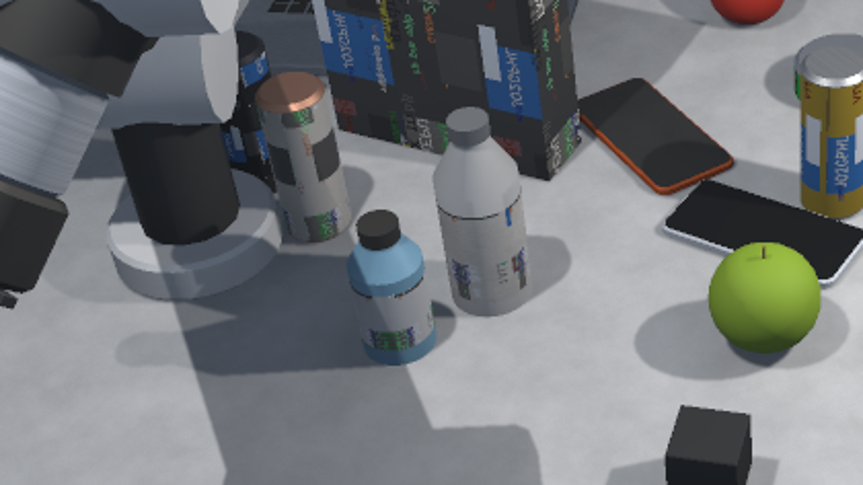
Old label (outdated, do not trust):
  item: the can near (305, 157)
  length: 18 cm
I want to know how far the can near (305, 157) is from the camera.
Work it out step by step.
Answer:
Actual span ~ 13.8 cm
Edge pixels: (285, 72), (324, 238)
Apparent span = sqrt((324 - 285)**2 + (238 - 72)**2) = 171 px
Focal length ~ 1740 px
Distance = focal length * actual span / apparent span = 1740 * 13.8 / 171 = 140.4 cm
